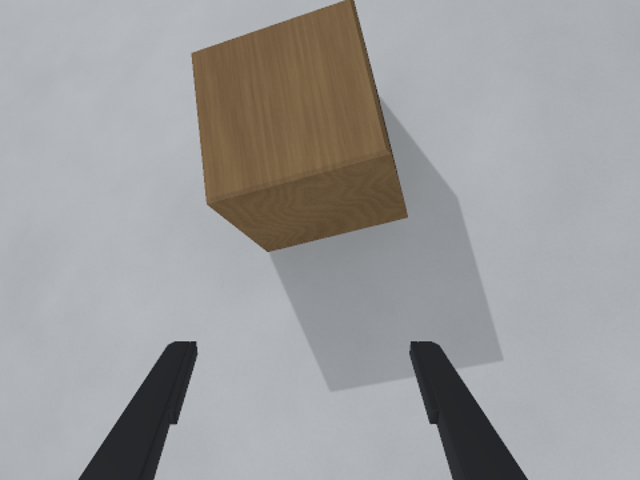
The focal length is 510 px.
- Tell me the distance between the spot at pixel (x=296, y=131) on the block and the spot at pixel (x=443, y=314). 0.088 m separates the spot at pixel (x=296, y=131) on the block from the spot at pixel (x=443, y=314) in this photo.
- It's 0.088 m.
